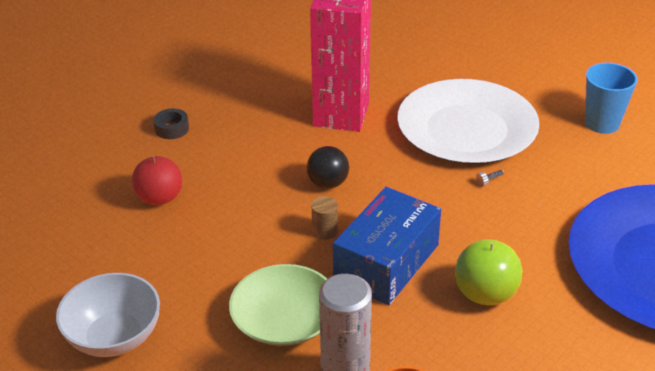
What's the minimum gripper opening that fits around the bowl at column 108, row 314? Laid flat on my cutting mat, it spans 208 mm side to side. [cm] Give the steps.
Actual size = 20.8 cm (given)
So the width is 20.8 cm.
